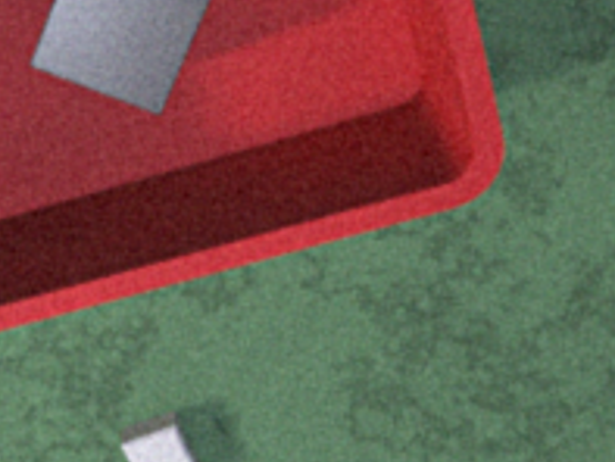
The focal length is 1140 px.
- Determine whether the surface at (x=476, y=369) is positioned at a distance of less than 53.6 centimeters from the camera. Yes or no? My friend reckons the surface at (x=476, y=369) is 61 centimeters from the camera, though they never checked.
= yes
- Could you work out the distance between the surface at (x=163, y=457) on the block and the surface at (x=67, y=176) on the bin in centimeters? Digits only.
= 11.8
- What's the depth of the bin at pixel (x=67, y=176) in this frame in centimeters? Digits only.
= 40.2
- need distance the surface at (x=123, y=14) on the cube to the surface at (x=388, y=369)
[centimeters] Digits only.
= 18.6
